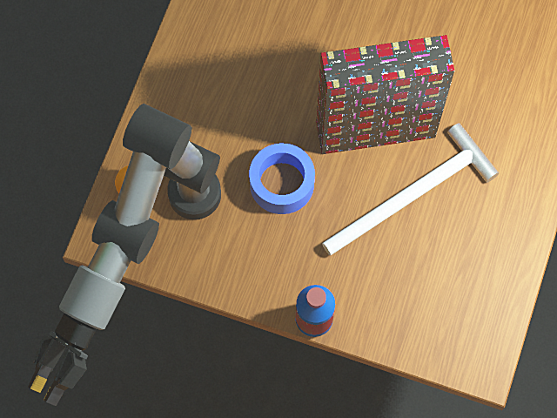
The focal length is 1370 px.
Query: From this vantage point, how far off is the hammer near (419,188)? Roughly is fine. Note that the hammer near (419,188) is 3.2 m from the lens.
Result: Depth: 3.2 m.
